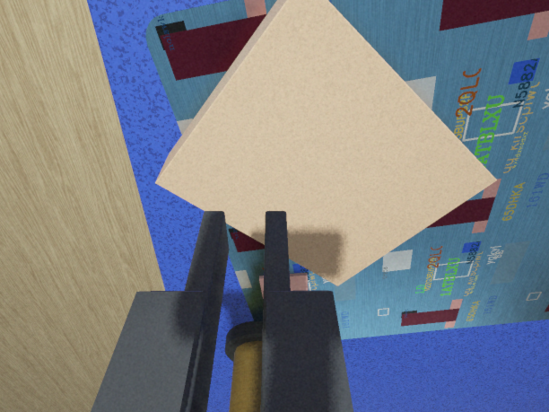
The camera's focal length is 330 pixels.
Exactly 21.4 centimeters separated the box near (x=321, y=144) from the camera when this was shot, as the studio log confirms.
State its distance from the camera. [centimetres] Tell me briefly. 21.4 cm, as you mentioned.
